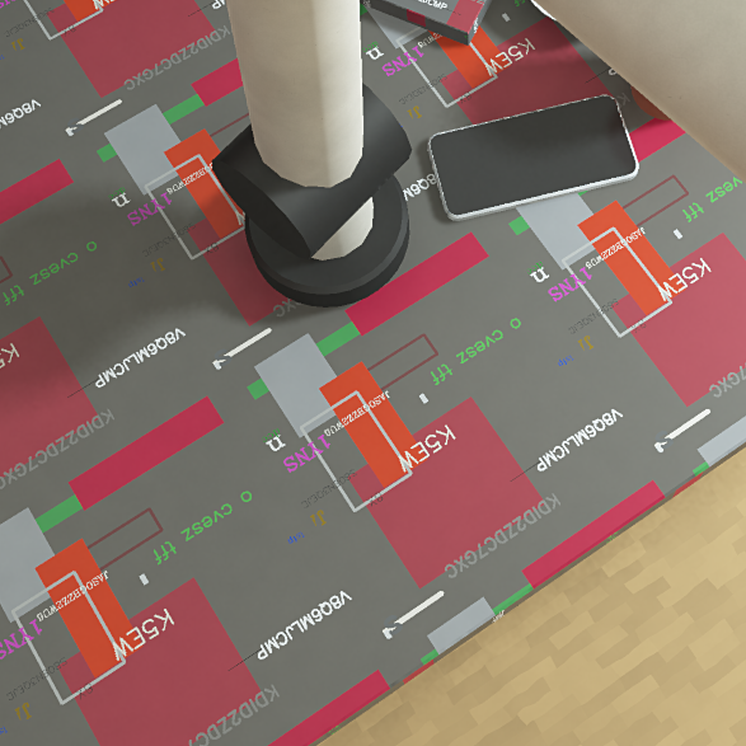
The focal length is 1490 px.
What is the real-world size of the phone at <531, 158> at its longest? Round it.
around 15 cm
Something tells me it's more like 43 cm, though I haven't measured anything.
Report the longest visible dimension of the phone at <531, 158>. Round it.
It's 15 cm long.
